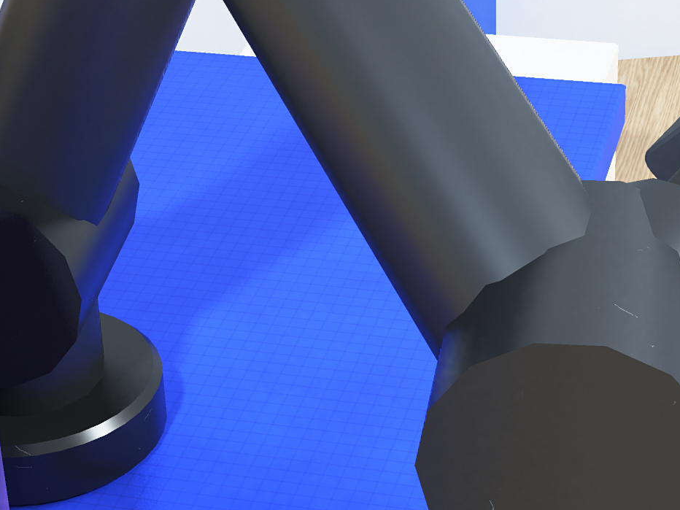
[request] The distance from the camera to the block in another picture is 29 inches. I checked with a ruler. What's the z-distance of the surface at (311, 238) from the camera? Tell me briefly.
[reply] Approximately 48 inches.
